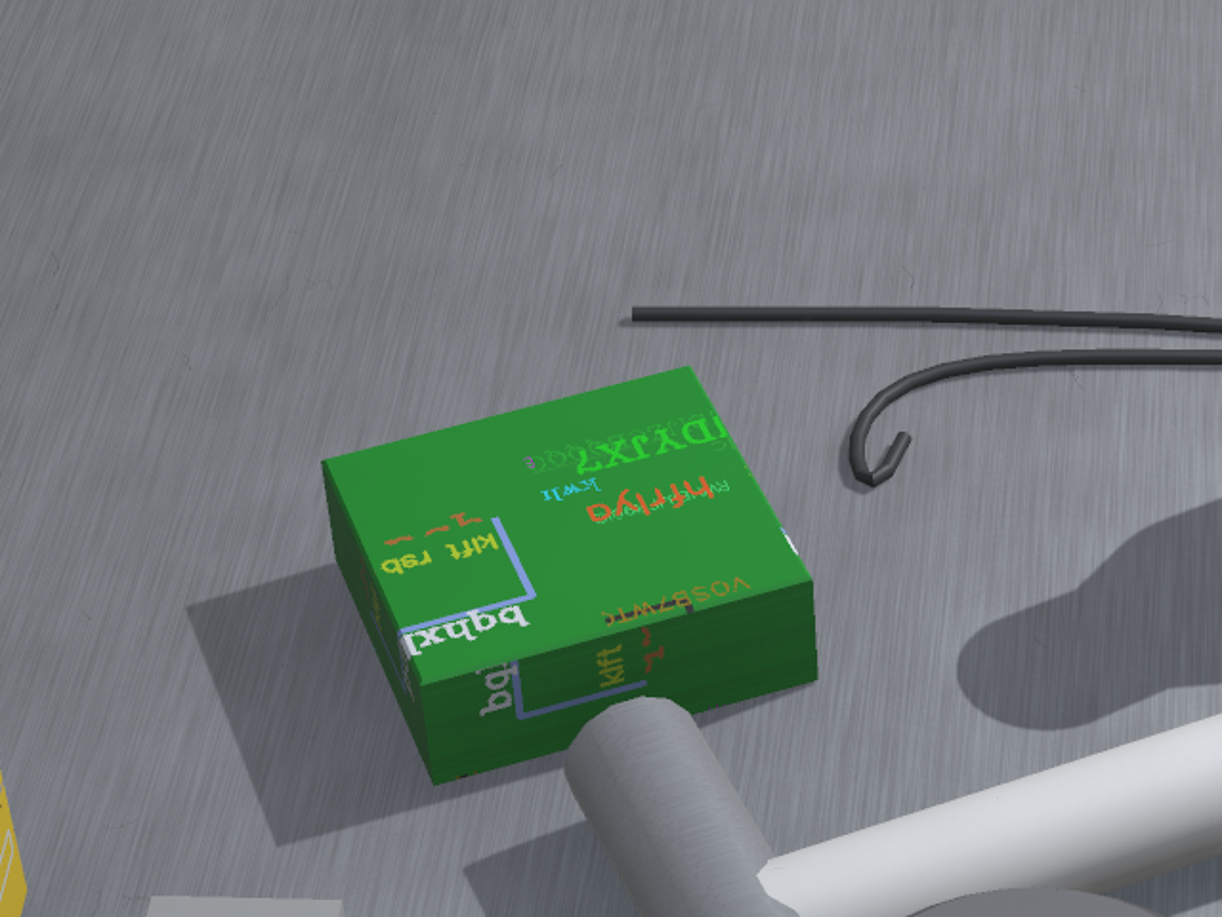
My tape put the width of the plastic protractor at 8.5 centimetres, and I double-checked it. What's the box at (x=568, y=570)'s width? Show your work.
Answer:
Distance from the camera ≈ 83.7 cm
Edges: (364, 626), (773, 514)
Size in pixels = √((773 − 364)² + (626 − 514)²) = 424 px
Focal length ≈ 4220 px
Real size = distance from the camera × size in pixels / focal length = 83.7 × 424 / 4220 = 8.4 cm
